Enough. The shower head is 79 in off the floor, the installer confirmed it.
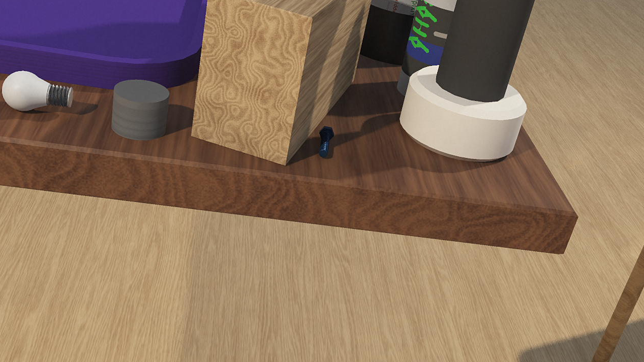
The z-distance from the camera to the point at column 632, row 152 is 97.3 in.
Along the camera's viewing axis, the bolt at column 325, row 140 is 19 in out.
